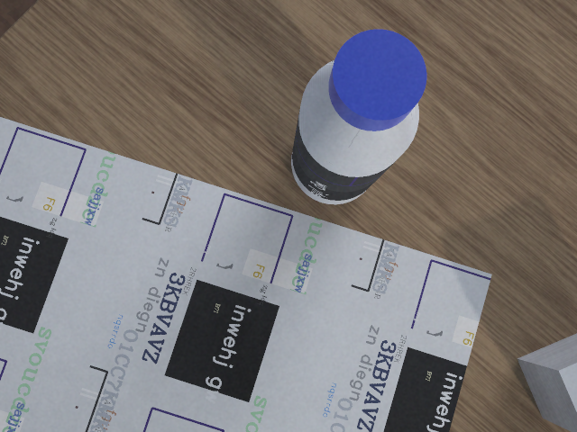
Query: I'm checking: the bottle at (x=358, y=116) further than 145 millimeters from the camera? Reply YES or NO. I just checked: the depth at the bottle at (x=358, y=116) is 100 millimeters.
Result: NO
